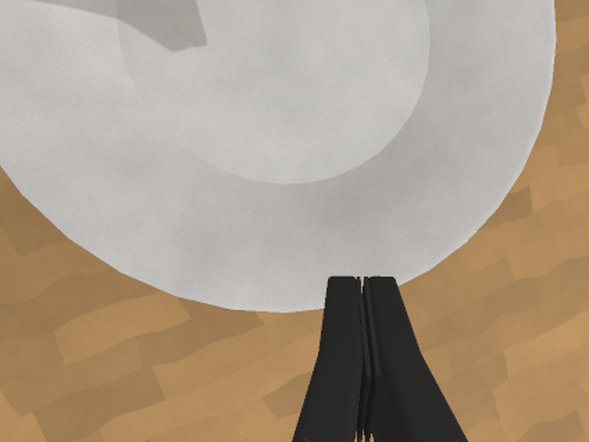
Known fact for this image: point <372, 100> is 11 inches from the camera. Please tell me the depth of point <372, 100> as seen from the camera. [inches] The stated value is 11 inches.
